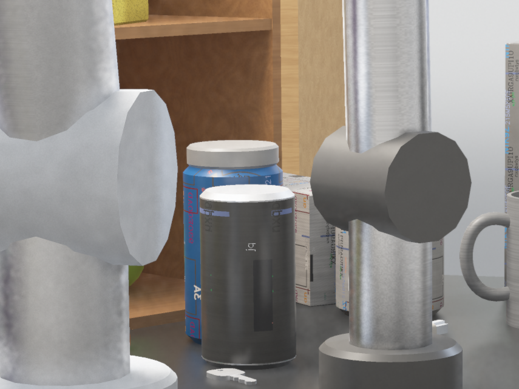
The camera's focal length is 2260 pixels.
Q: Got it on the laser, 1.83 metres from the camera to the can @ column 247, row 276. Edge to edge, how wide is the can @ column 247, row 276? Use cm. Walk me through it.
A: Depth = 183.0 cm, as given
Opposite edges: (201, 277), (295, 276)
Span in pixels = √((295 − 201)² + (277 − 276)²) = 94 px
True span = depth × span in pixels ÷ focal length = 183.0 × 94 ÷ 2260 = 7.6 cm
